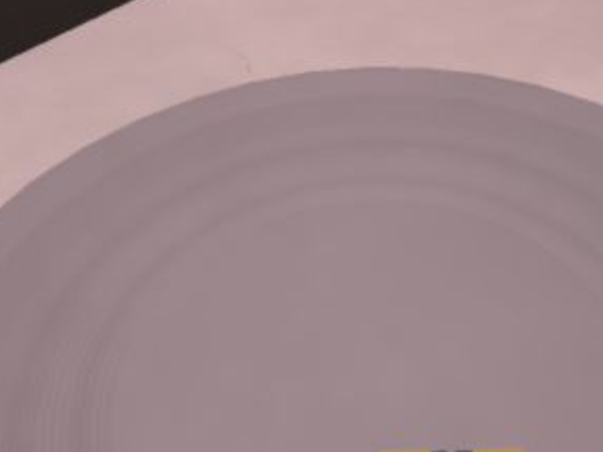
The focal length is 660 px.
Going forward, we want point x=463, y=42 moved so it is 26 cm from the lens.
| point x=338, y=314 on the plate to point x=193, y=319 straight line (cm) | 4.3 |
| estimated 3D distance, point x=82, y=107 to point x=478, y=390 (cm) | 21 |
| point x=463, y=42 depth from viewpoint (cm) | 31.2 |
